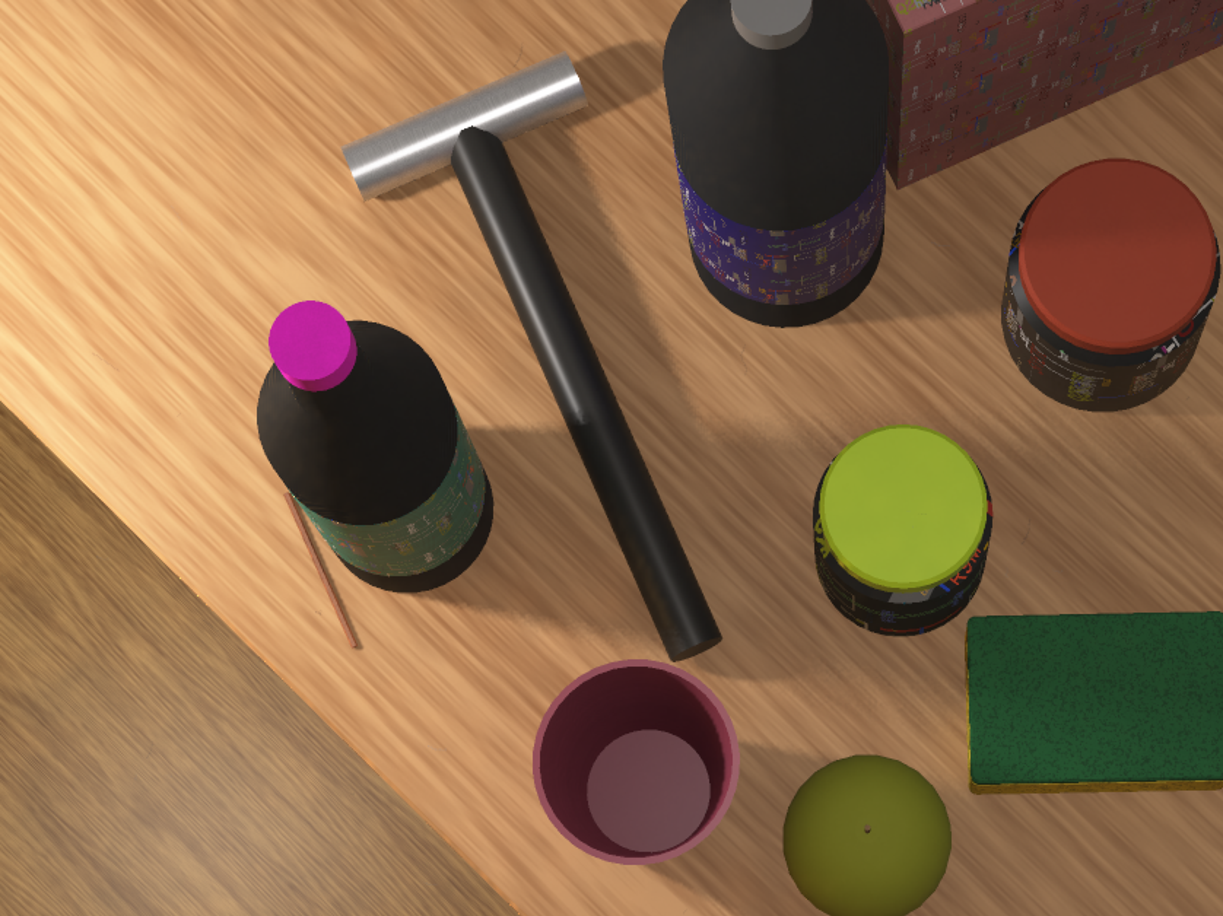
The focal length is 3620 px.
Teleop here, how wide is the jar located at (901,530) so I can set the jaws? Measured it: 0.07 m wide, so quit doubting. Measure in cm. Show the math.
Actual size ~ 7.0 cm (your figure)
No estimate is needed, so the answer is 7.0 cm.
